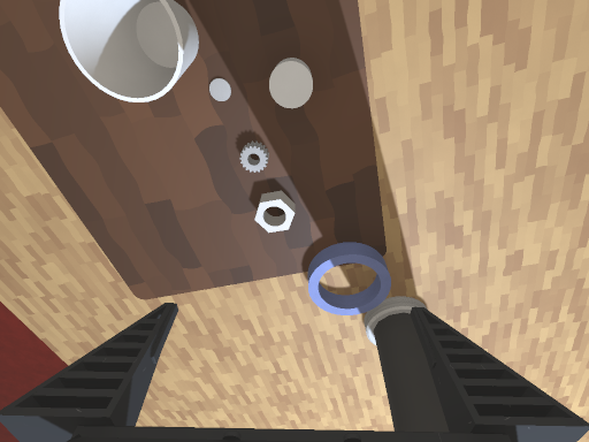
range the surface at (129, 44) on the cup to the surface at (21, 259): 0.324 meters
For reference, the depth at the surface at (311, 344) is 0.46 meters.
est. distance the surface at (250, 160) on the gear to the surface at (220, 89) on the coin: 0.067 meters
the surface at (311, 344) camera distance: 0.46 meters
